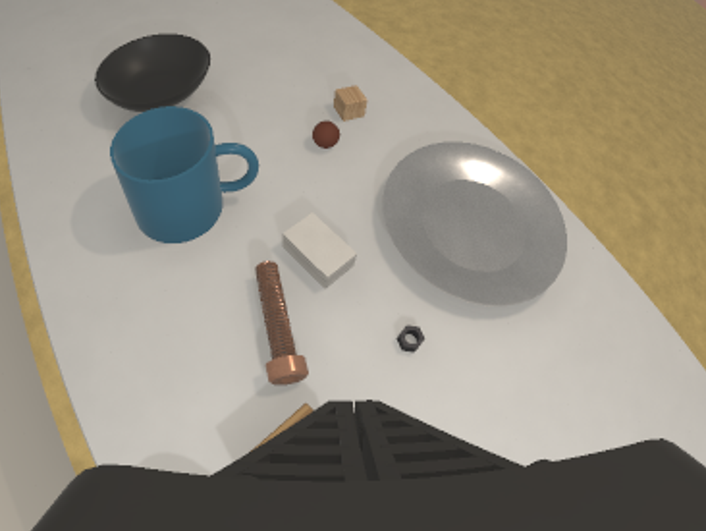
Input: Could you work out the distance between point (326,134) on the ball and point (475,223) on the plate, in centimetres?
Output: 17.5 cm
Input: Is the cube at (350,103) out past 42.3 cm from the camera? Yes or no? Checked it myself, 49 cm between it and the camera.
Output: yes
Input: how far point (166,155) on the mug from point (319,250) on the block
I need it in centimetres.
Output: 17.9 cm
